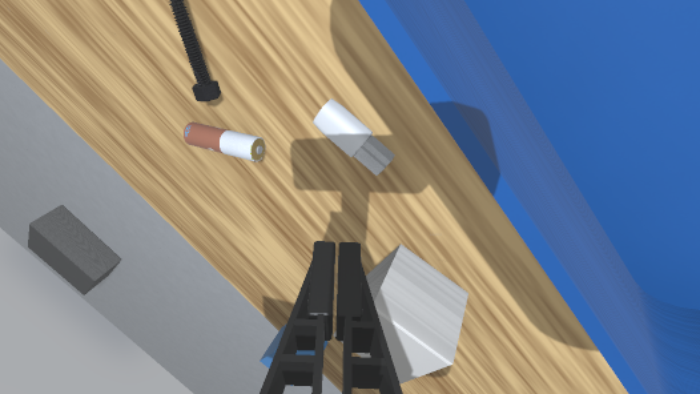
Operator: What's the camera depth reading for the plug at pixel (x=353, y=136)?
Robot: 0.16 m.
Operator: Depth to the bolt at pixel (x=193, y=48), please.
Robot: 0.174 m.
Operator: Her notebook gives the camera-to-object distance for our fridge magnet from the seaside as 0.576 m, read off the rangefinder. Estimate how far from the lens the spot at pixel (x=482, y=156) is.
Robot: 0.085 m.
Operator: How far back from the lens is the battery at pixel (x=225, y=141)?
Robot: 0.196 m.
